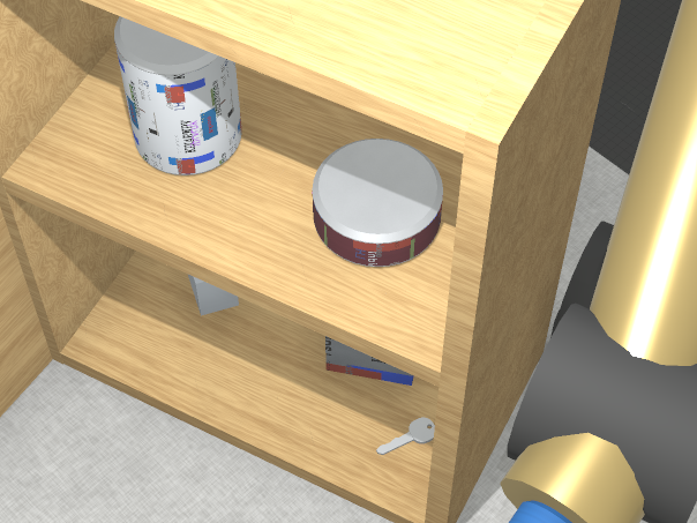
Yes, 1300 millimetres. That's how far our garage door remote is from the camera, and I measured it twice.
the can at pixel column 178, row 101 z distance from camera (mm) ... 888
